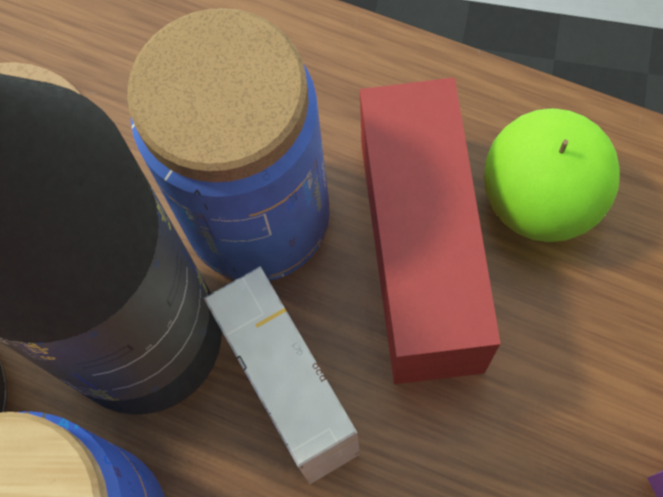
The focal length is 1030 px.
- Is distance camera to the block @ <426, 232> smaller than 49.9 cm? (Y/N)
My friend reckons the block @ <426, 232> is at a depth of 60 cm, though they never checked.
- Y
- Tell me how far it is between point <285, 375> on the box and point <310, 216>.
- approximately 7.6 cm
